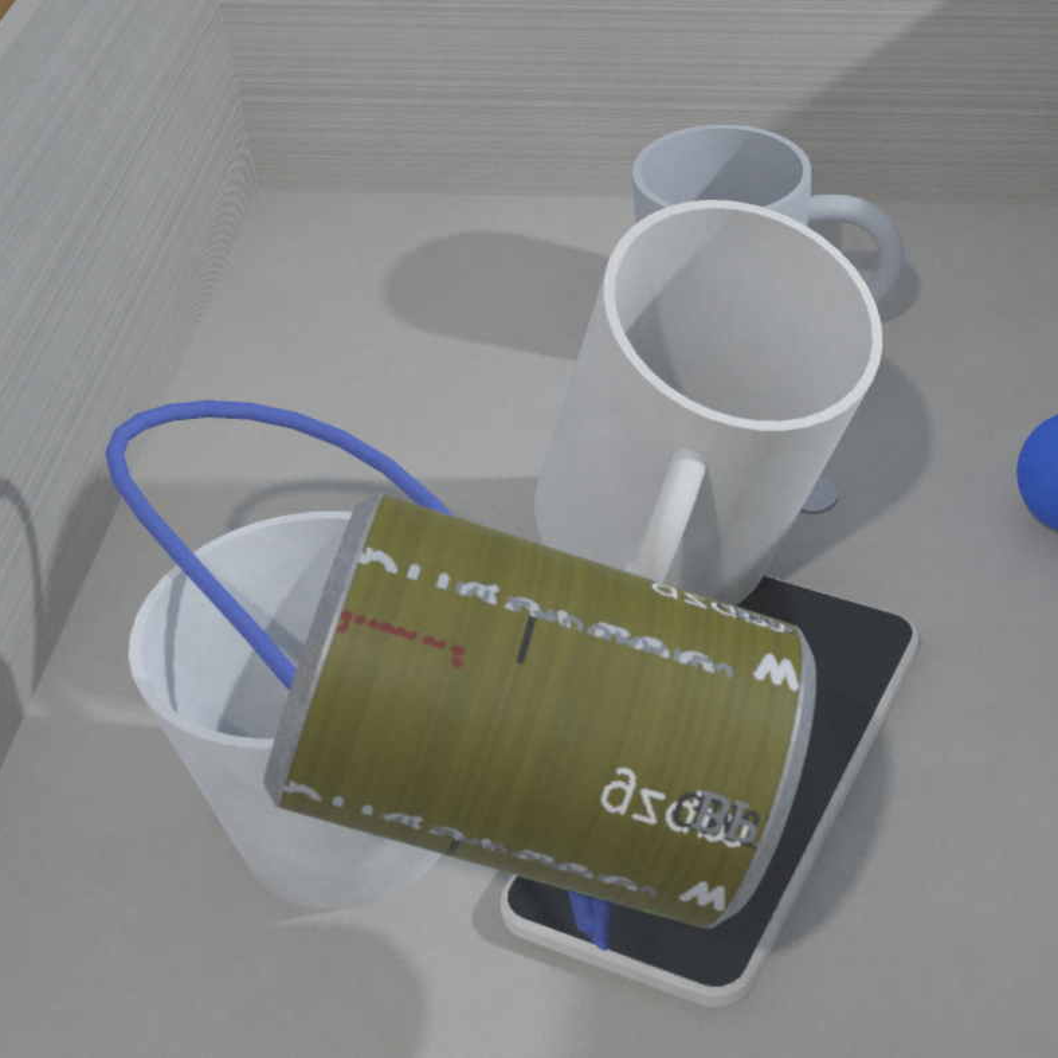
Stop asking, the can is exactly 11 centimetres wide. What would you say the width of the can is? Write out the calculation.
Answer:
Actual size ≈ 11.0 cm (your figure)
There's nothing to calculate: the width is 11.0 cm.
